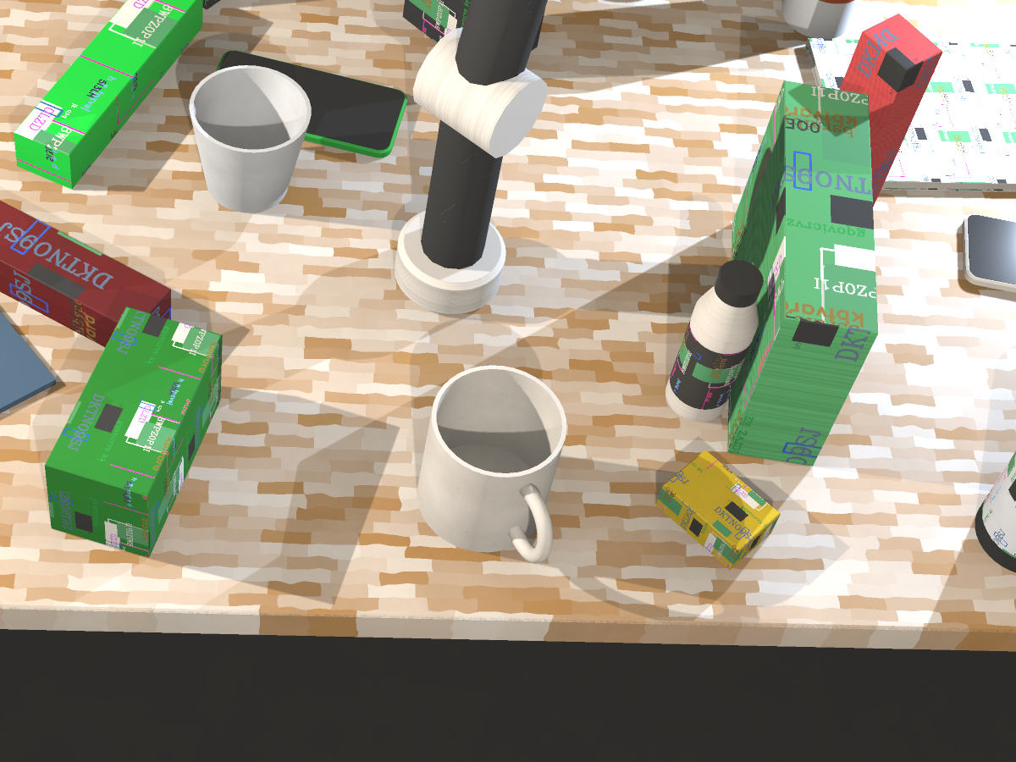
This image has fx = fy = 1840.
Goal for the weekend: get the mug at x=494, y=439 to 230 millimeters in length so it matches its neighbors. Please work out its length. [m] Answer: 0.12 m
